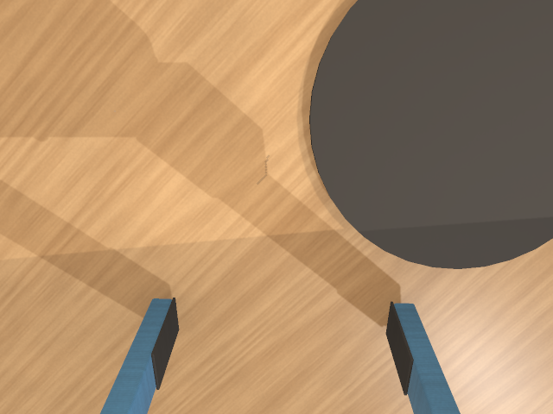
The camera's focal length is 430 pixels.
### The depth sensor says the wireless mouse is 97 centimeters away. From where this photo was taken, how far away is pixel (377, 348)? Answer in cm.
15.7 centimeters, roughly.

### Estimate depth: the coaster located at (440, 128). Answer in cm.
Close to 13.6 centimeters.

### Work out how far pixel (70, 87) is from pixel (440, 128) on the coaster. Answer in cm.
approx 11.9 centimeters

